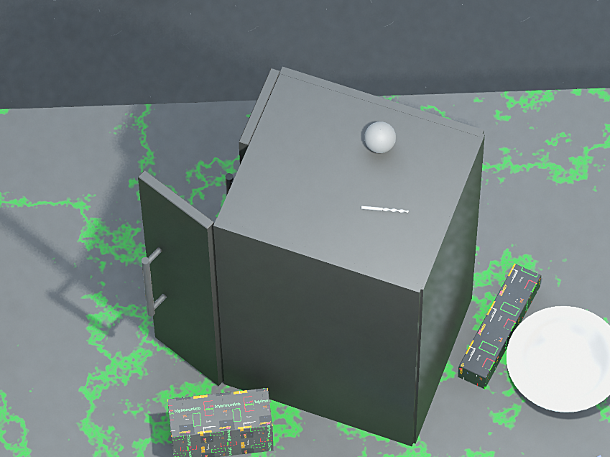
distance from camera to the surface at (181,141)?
5.11 m
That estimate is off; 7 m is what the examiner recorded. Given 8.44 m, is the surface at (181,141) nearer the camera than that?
yes
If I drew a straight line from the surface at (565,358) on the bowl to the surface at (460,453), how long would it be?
0.3 m
